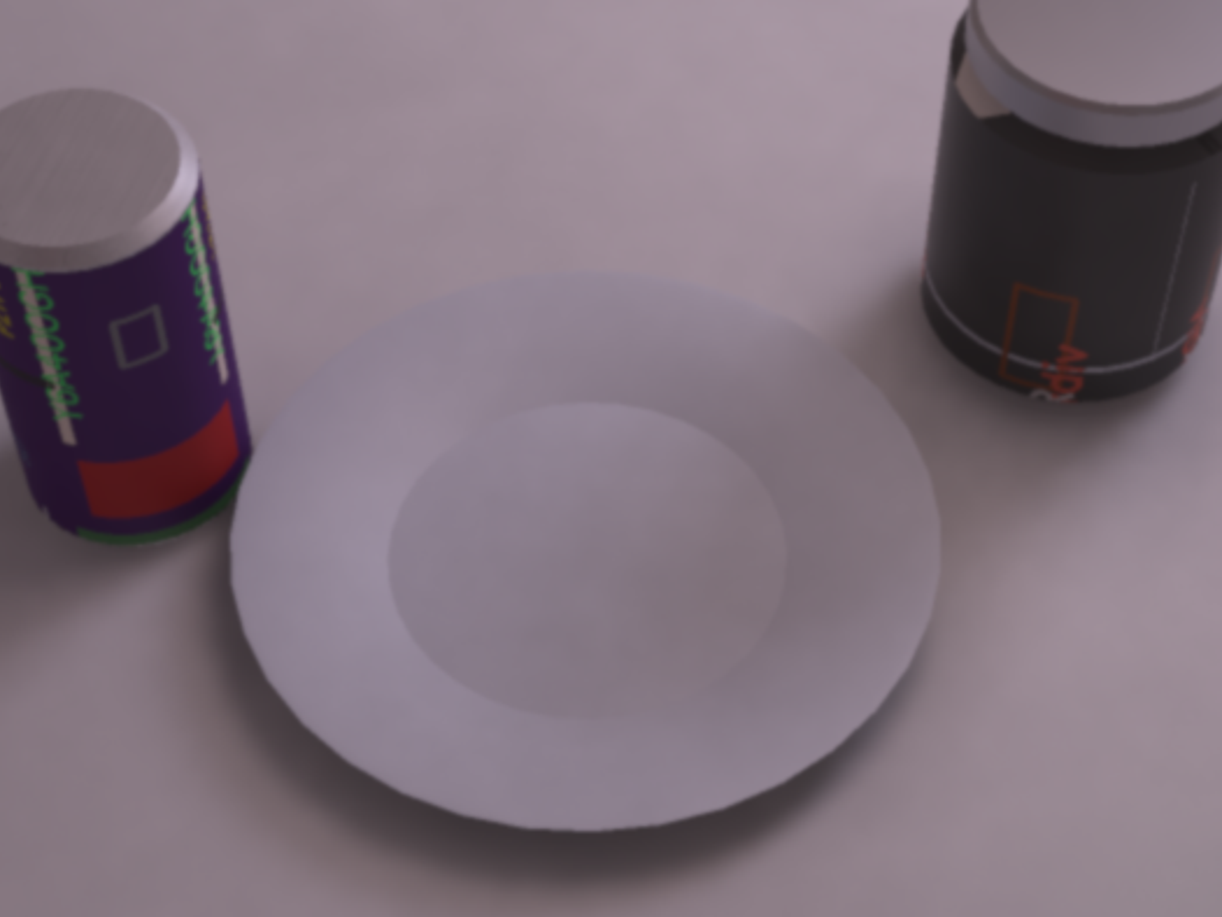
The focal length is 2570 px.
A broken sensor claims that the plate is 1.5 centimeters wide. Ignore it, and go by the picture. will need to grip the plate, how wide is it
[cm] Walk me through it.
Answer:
Distance from the camera ≈ 72.6 cm
Edge pixels: (231, 550), (939, 550)
Apparent size = 939 - 231 = 708 px
Physical size = distance from the camera * apparent size / focal length = 72.6 * 708 / 2570 = 20.0 cm
